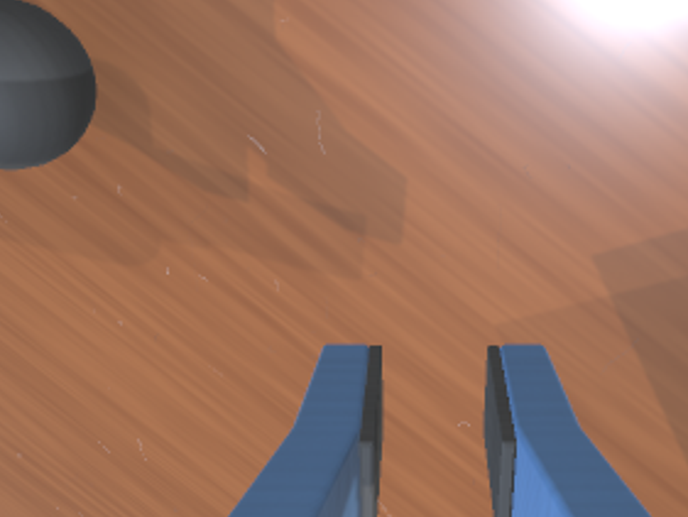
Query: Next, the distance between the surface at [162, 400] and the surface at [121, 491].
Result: 61 mm.
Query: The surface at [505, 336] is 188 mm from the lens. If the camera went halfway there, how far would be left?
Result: 94 mm.
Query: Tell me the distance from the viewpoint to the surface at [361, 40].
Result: 168 mm.
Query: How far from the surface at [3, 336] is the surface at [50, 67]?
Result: 135 mm.
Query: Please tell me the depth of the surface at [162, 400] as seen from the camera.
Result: 263 mm.
